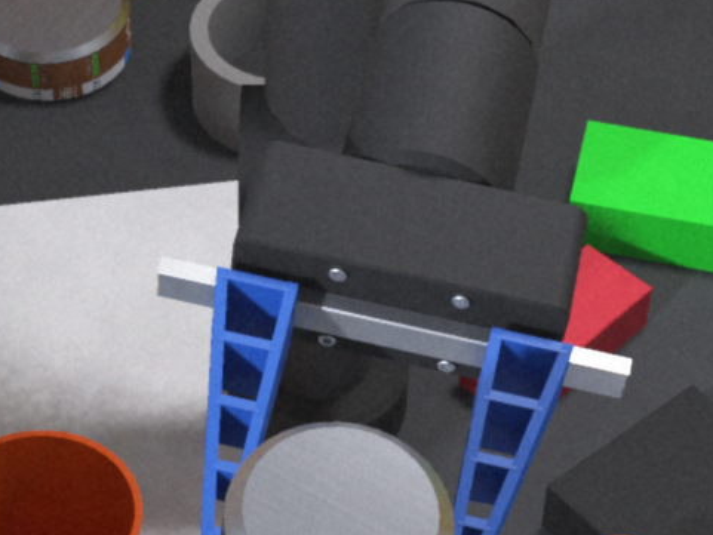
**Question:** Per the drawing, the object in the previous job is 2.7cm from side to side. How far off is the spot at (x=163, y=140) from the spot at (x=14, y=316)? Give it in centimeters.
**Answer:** Somewhere around 13.9 cm.

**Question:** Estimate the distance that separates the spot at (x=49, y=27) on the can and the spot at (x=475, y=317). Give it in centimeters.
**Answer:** Around 64.4 cm, point to point.

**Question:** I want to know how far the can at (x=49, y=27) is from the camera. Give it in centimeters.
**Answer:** I'd estimate 126 cm.

